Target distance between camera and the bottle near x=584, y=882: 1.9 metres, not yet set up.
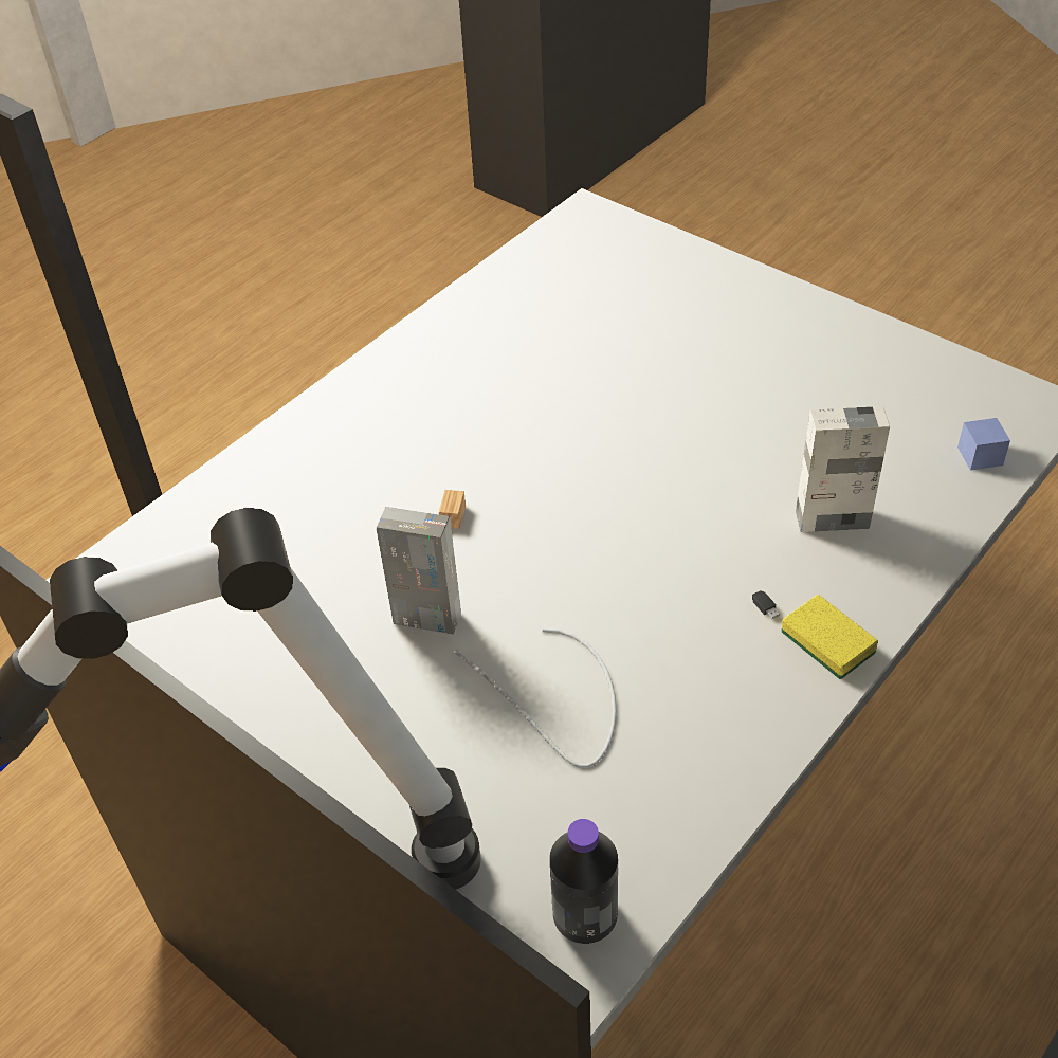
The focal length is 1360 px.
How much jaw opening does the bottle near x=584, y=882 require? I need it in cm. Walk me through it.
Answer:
Distance from the camera ≈ 135.2 cm
Edge pixels: (550, 881), (617, 881)
Size in pixels = 617 − 550 = 67 px
Physical size = distance from the camera × size in pixels / focal length = 135.2 × 67 / 1360 = 6.7 cm
